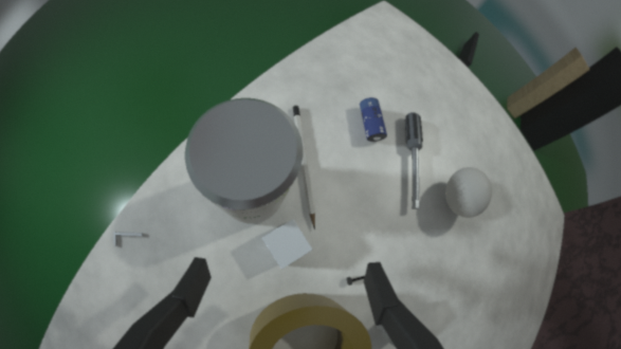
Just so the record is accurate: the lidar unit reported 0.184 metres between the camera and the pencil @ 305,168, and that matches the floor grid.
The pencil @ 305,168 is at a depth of 0.184 metres.
